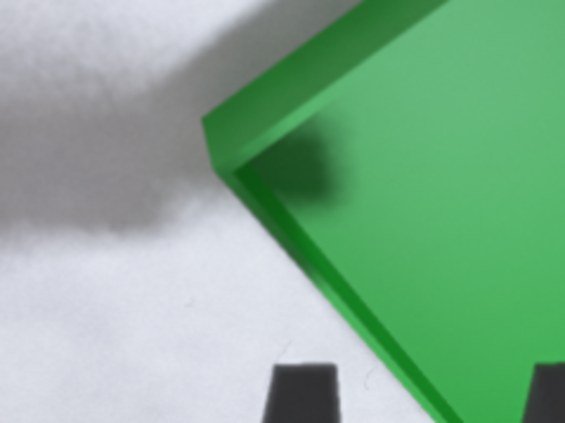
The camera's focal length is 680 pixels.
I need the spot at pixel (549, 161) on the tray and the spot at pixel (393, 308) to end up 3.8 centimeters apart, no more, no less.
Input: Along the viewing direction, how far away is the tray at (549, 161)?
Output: I'd say 15 centimeters.
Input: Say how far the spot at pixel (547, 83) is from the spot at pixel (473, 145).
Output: Estimated: 2 centimeters.
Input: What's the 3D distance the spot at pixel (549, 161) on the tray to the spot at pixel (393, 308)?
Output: Close to 5 centimeters.
